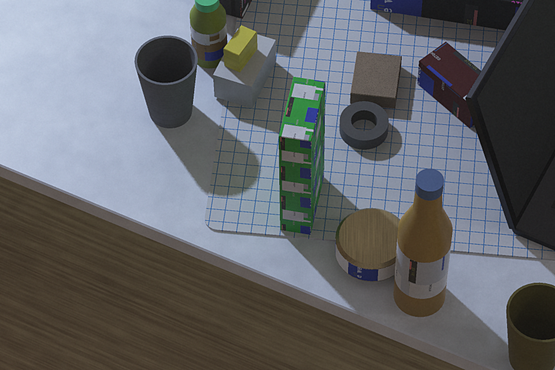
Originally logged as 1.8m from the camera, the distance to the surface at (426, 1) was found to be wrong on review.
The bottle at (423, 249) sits 2.2m from the camera.
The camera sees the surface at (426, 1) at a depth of 2.5m.
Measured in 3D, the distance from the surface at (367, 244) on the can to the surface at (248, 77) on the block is 0.3m.
